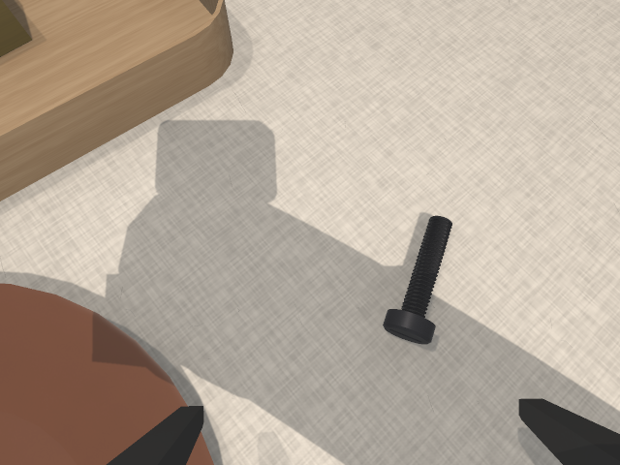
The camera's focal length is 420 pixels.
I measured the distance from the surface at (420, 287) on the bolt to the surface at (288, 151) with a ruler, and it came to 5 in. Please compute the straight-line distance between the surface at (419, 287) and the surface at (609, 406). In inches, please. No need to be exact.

5 in

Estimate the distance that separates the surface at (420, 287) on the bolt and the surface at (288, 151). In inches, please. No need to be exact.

5 in

